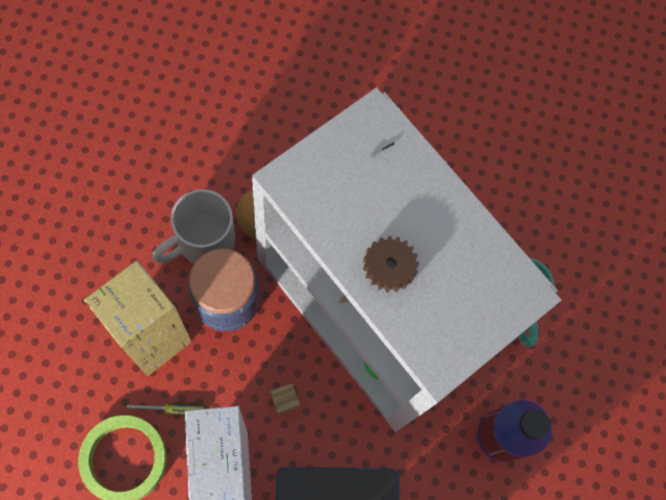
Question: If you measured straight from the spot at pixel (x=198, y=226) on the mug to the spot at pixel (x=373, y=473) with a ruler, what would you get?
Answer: roughly 379 millimetres

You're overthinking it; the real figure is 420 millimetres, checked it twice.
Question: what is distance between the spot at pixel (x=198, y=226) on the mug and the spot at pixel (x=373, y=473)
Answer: 420 millimetres

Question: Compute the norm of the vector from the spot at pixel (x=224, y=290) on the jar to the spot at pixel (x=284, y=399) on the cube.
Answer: roughly 172 millimetres

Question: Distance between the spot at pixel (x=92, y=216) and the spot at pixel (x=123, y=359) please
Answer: roughly 213 millimetres

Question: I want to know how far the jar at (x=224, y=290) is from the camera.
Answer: roughly 1119 millimetres

